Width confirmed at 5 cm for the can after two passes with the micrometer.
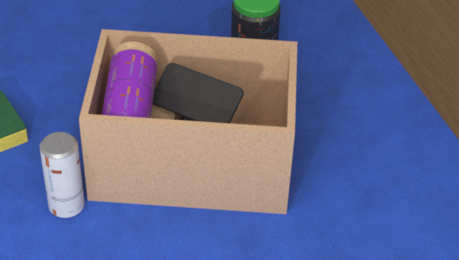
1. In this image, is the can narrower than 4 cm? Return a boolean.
False
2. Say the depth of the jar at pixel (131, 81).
134 cm
